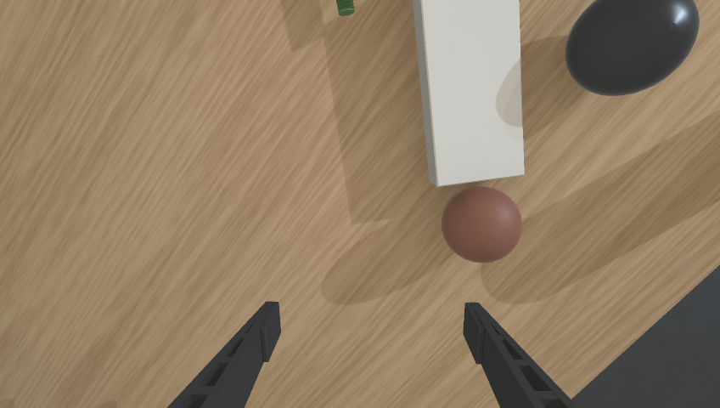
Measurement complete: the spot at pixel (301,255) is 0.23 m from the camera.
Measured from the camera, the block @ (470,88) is 0.181 m away.
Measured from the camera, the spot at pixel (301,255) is 0.23 m away.
